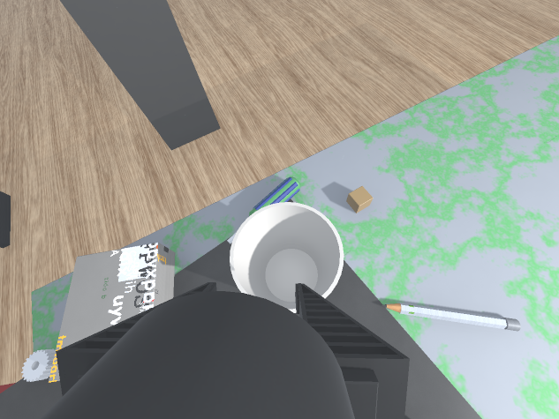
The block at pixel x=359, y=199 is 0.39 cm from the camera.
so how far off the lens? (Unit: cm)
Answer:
That 0.39 cm doesn't fit this picture. I'd estimate 29 cm.
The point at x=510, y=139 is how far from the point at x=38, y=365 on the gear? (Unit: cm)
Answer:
61.3 cm
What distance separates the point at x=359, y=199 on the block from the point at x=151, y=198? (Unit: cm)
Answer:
135.8 cm
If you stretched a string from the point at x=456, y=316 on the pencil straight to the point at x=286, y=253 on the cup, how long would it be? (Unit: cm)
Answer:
17.5 cm
